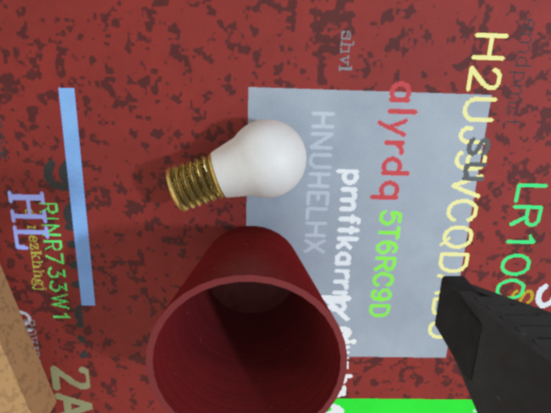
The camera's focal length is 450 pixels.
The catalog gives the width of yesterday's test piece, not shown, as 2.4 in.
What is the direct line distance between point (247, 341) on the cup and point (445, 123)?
6.8 in.

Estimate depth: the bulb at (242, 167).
8.9 in.

